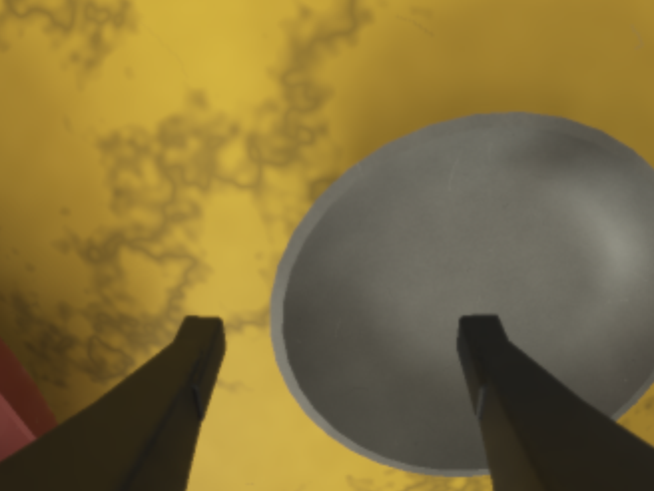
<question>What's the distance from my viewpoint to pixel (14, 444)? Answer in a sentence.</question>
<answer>The camera depth at pixel (14, 444) is 18.7 cm.</answer>
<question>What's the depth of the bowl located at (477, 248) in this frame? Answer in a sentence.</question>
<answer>The camera sees the bowl located at (477, 248) at a depth of 13.5 cm.</answer>
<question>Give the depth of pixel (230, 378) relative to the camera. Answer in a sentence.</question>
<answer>Pixel (230, 378) is at a depth of 16.5 cm.</answer>
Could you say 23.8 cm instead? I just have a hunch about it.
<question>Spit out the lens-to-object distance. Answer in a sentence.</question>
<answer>Pixel (230, 378) is at a depth of 16.5 cm.</answer>
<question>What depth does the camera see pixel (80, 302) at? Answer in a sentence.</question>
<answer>The z-distance from the camera to pixel (80, 302) is 15.7 cm.</answer>
